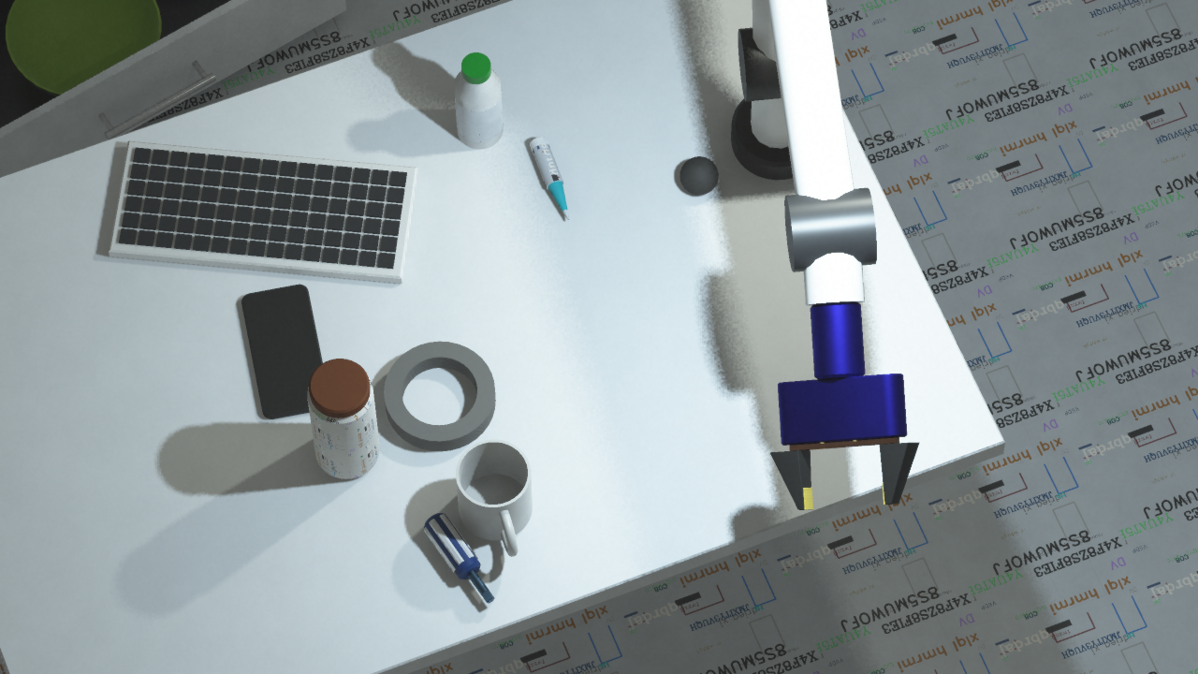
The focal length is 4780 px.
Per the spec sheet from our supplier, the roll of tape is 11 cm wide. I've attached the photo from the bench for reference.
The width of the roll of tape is 11 cm.
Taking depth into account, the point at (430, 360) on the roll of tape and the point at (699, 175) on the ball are 33 cm apart.
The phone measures 7 cm across.
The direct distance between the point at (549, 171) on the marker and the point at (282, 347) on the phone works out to 33 cm.
